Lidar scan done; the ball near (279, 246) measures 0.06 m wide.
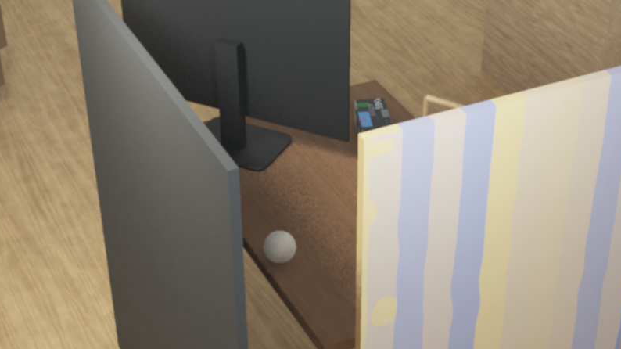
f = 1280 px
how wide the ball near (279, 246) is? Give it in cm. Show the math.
Physical size = 6.0 cm (as stated)
No estimate is needed, so the answer is 6.0 cm.
